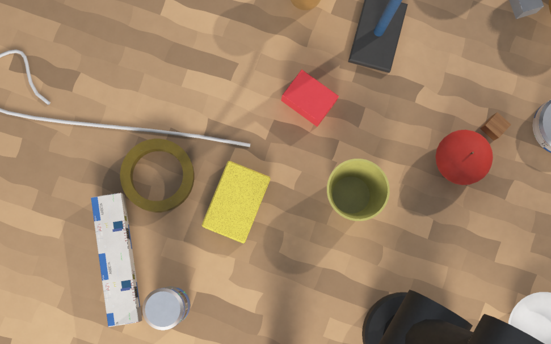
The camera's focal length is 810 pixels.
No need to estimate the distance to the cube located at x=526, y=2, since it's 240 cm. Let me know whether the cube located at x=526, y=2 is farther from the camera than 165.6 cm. Yes
